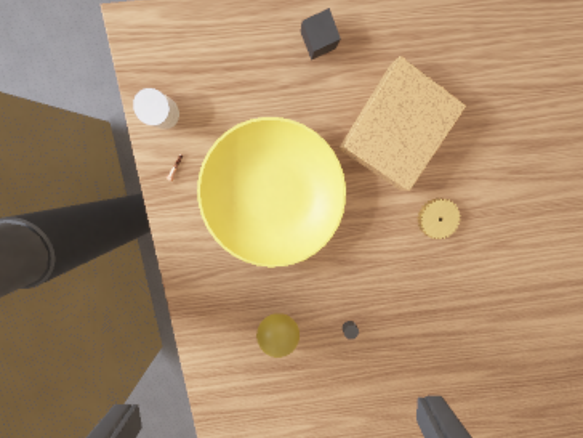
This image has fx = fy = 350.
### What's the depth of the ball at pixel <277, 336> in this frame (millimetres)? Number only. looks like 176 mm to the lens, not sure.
420

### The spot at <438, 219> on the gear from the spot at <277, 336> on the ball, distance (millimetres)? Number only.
253

